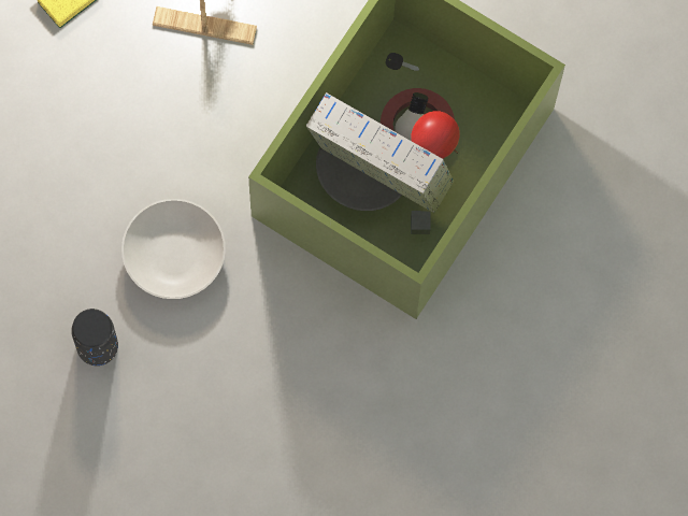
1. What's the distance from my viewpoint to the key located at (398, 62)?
Around 4.79 m
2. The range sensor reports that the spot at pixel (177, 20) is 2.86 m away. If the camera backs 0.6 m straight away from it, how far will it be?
3.46 m
